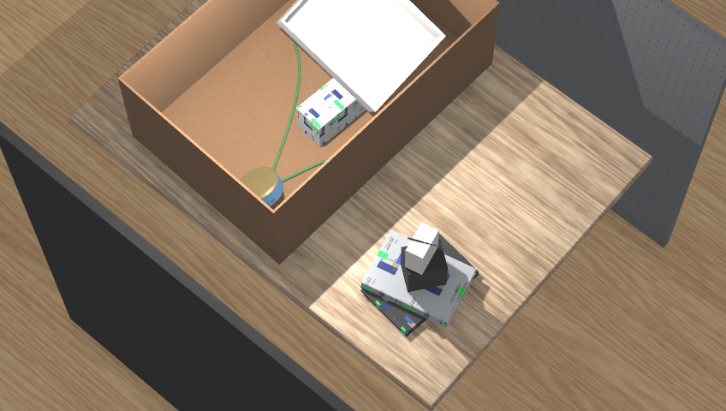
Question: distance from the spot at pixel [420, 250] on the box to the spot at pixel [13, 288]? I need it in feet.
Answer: 4.5 feet.

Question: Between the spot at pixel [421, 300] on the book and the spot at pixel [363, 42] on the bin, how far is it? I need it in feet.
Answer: 1.7 feet.

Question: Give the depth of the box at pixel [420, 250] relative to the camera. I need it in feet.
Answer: 9.9 feet.

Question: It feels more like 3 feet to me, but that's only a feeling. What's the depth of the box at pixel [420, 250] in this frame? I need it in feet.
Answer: 9.9 feet.

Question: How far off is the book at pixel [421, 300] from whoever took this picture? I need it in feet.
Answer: 10.3 feet.

